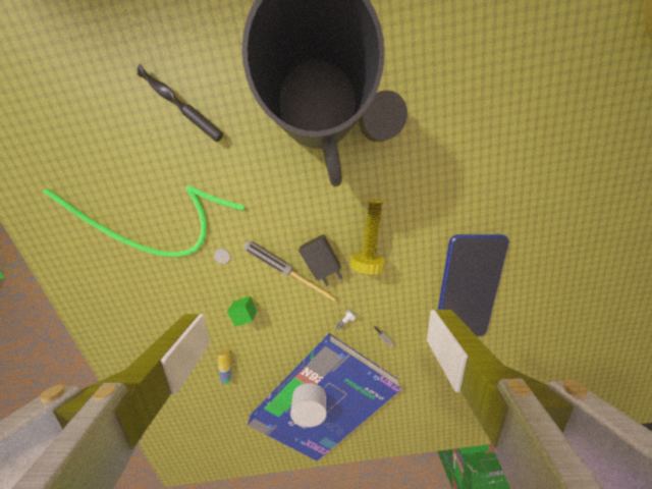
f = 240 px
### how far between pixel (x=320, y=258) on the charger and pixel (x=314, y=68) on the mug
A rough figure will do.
19 centimetres

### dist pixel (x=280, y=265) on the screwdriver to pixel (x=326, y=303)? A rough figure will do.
8 centimetres

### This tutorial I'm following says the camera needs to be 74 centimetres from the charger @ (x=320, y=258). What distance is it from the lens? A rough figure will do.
27 centimetres

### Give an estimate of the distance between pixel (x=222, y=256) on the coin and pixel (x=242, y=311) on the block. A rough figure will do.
7 centimetres

